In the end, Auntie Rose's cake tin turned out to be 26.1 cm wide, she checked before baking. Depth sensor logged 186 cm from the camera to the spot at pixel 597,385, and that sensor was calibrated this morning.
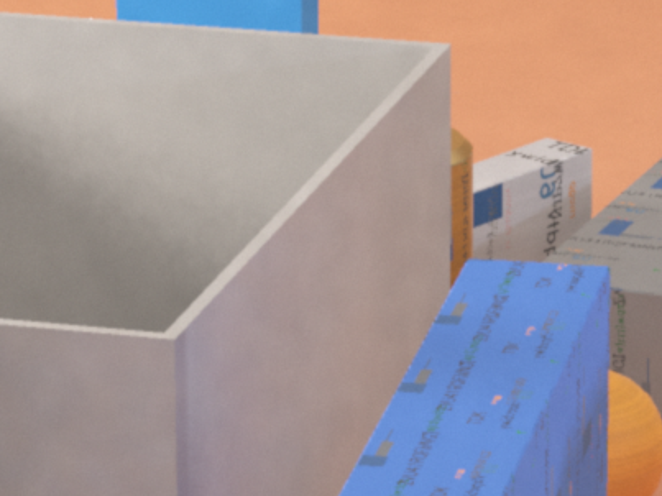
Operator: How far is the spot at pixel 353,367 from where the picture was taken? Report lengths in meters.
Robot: ~2.14 m
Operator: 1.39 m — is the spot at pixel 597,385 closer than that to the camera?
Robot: no
